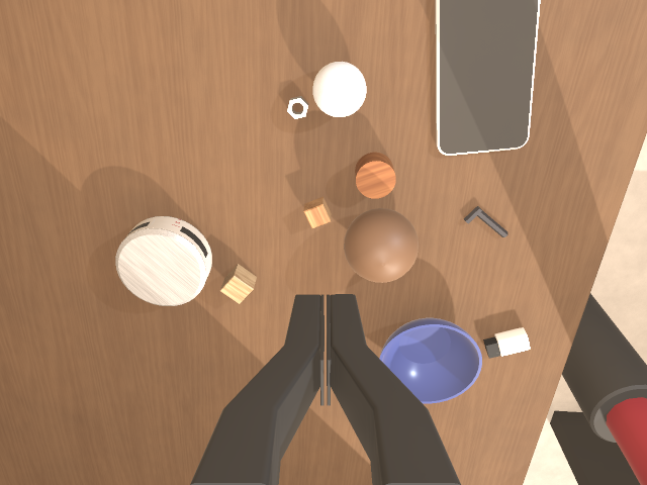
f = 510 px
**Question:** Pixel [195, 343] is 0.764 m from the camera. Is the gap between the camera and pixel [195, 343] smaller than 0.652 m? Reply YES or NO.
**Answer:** NO

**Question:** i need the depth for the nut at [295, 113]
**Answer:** Depth: 0.59 m.

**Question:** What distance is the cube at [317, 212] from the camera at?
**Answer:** The depth is 0.629 m.

